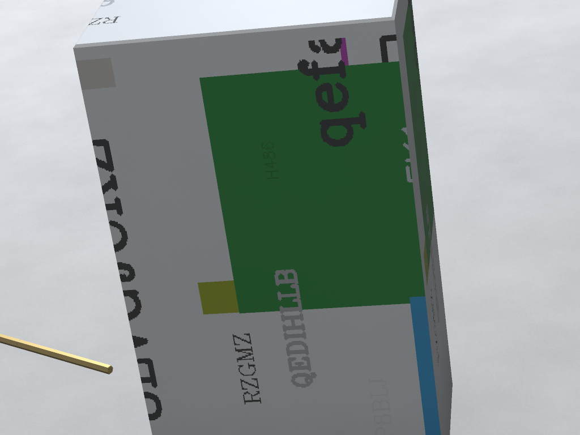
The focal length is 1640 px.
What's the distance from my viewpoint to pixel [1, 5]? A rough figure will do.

roughly 107 cm

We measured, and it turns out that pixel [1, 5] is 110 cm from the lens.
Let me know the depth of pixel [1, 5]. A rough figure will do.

110 cm

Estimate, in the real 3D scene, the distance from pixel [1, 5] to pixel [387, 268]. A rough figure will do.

roughly 65 cm

